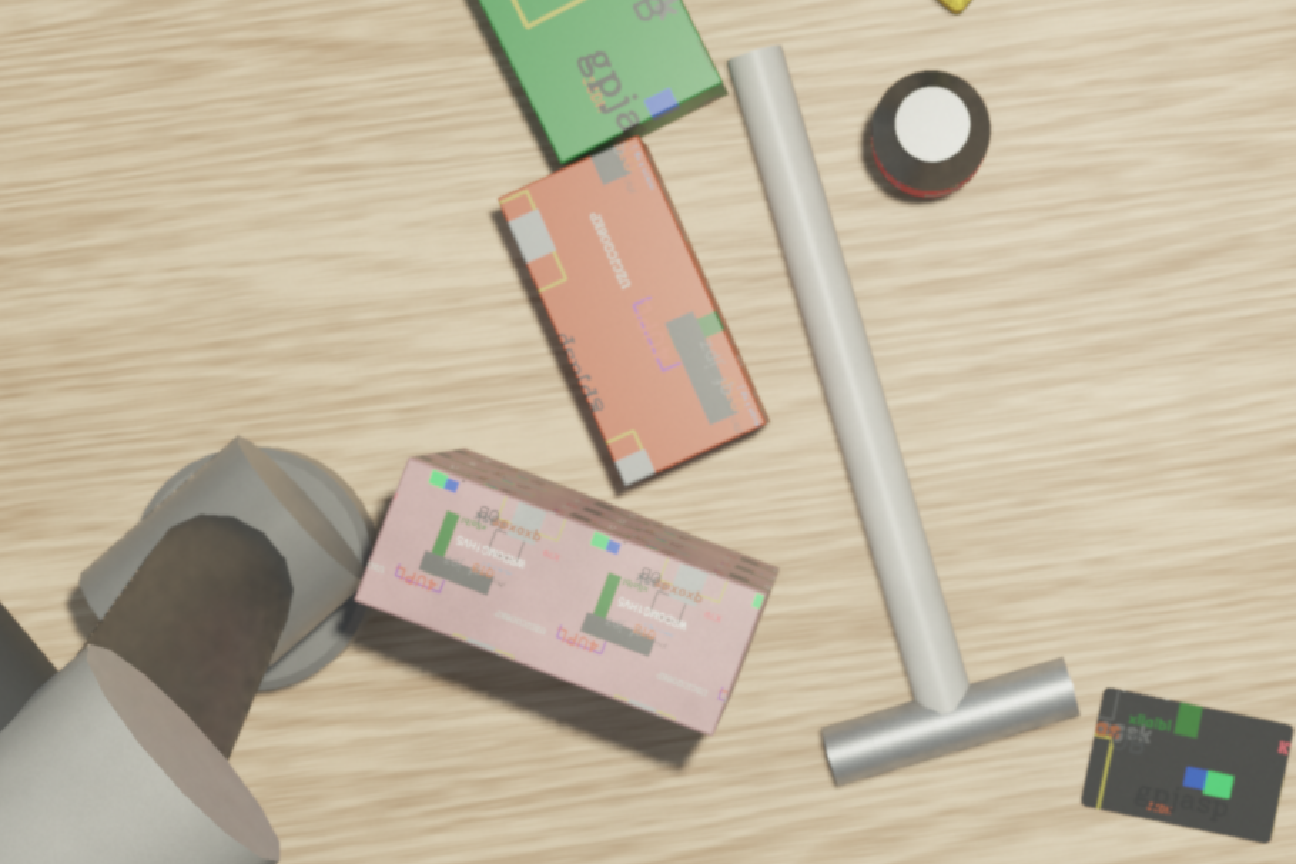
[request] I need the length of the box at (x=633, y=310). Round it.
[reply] 13 cm
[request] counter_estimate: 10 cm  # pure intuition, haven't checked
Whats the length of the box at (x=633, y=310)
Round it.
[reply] 13 cm
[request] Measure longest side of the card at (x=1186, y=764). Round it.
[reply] 9 cm
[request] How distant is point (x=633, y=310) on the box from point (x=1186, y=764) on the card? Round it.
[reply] 32 cm
